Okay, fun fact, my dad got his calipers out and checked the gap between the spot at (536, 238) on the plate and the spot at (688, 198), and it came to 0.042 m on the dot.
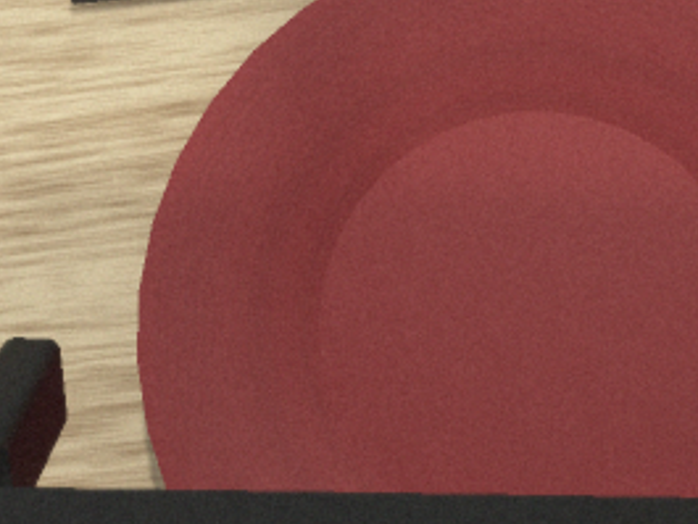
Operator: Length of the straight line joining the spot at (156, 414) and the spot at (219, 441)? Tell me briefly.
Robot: 0.018 m
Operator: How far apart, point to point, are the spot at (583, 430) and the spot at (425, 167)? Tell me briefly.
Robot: I get 0.083 m.
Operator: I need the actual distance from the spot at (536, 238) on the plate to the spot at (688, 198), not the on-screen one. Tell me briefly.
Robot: Straight line: 0.042 m.
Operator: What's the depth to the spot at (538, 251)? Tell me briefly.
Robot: It's 0.345 m away.
